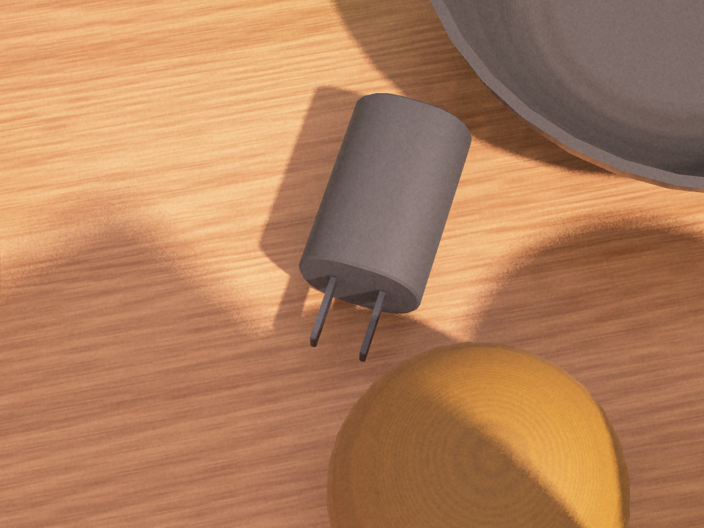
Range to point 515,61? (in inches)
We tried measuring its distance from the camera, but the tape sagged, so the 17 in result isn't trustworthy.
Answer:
14.3 in
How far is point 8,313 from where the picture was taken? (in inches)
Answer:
13.8 in
